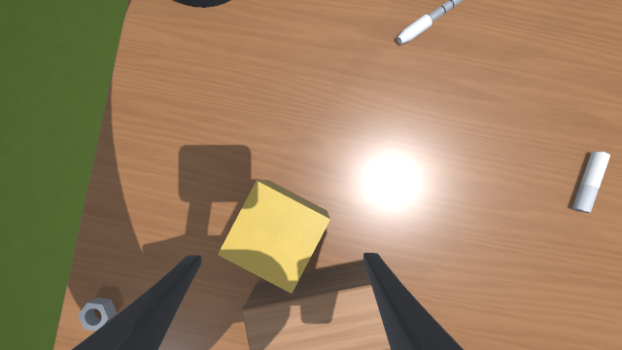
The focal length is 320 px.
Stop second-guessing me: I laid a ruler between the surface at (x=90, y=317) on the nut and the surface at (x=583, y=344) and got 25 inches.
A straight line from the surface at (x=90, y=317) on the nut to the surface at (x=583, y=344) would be 25 inches long.
